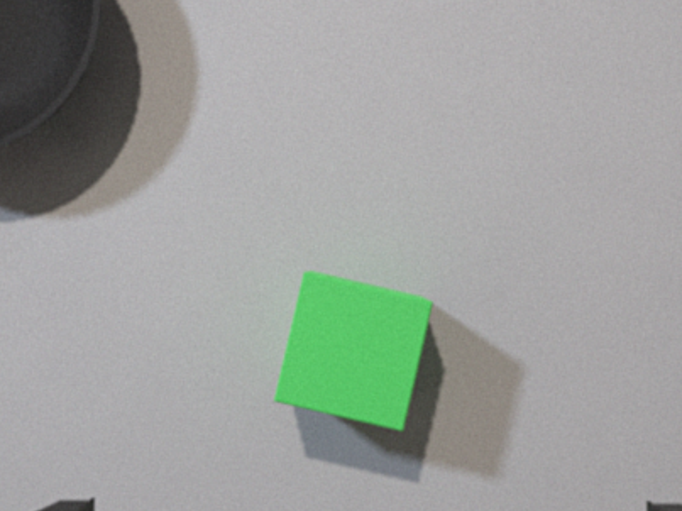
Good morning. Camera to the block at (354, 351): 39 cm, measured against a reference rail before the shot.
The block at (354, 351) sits 39 cm from the camera.
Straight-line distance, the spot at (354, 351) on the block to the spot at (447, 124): 16.3 cm.
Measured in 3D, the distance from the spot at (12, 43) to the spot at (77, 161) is 8.2 cm.
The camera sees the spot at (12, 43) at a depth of 46.2 cm.
